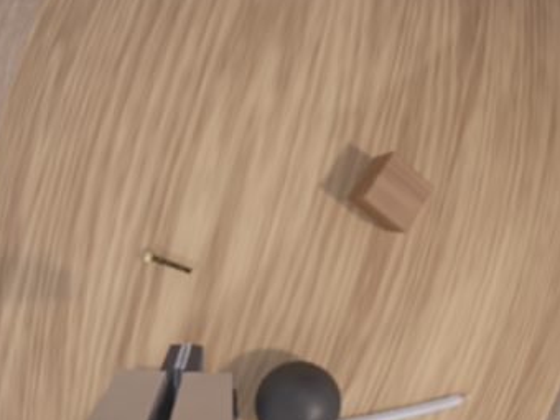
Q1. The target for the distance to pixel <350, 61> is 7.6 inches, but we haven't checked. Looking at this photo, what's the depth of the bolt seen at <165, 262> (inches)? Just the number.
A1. 9.6

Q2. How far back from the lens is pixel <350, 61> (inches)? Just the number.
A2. 10.7

